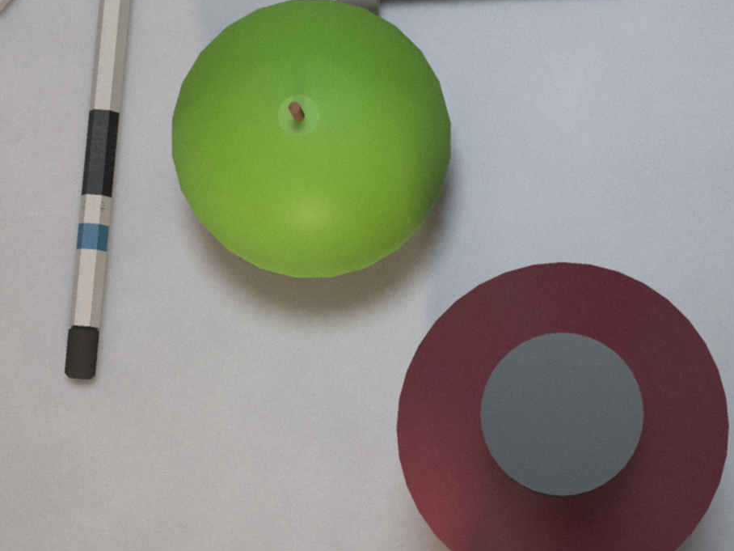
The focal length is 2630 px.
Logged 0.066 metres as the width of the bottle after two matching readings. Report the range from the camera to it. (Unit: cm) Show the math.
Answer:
Physical span = 6.6 cm (given)
Endpoints: (445, 545), (679, 311)
Apparent span = √((679 - 445)² + (545 - 311)²) = 331 px
Distance from the camera = focal length · physical span / apparent span = 2630 · 6.6 / 331 = 52.4 cm
